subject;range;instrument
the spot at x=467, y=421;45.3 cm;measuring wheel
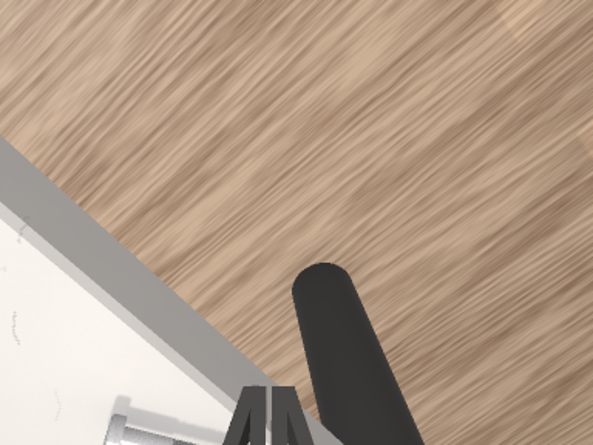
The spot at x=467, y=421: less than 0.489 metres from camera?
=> Yes.
